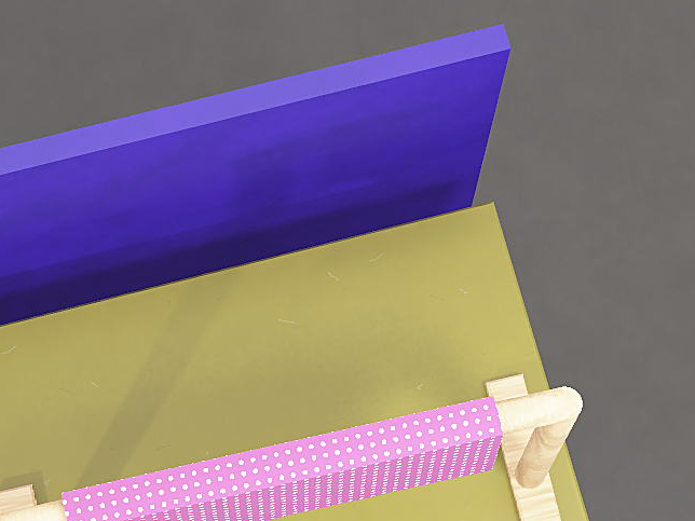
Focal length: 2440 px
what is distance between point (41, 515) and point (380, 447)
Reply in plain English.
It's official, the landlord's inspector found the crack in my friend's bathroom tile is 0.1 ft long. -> About 0.8 ft, straight-line.
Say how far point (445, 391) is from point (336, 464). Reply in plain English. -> Somewhere around 1 ft.
